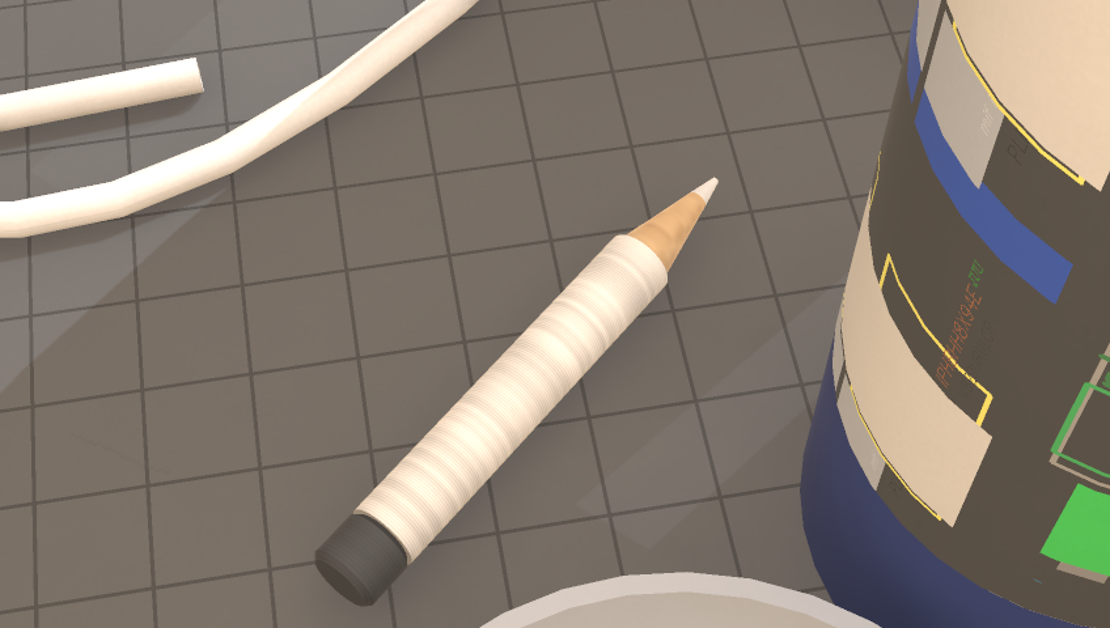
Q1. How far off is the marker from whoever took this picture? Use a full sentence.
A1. The marker has a depth from the camera of 27.8 centimetres.

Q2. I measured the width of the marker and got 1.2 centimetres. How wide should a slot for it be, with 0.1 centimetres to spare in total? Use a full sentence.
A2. Going by the figure you gave, it's 1.3 centimetres.

